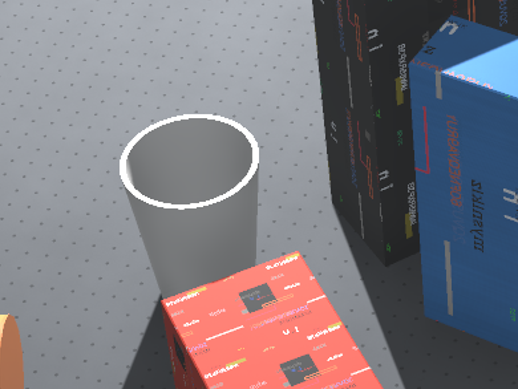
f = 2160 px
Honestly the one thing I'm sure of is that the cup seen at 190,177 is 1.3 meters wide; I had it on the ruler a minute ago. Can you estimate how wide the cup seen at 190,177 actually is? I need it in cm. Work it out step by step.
1.3 meters can't be right, so I'll go by the picture.
Depth ≈ 110.2 cm
Opposite edges: (135, 219), (258, 177)
Apparent span = √((258 − 135)² + (219 − 177)²) = 130 px
Actual span = depth × apparent span ÷ focal length = 110.2 × 130 ÷ 2160 = 6.6 cm
